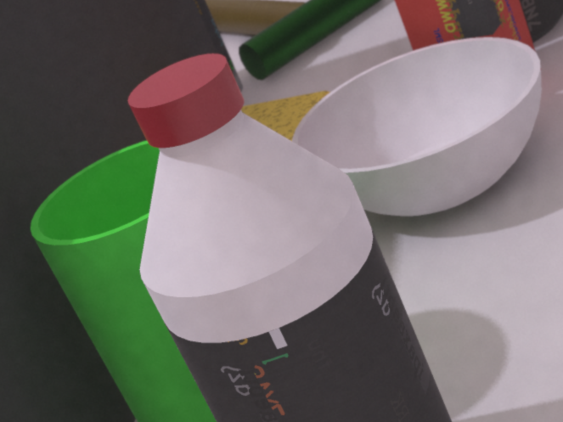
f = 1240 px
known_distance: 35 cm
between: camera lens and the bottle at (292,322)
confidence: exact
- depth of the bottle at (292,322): 35 cm.
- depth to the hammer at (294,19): 81 cm.
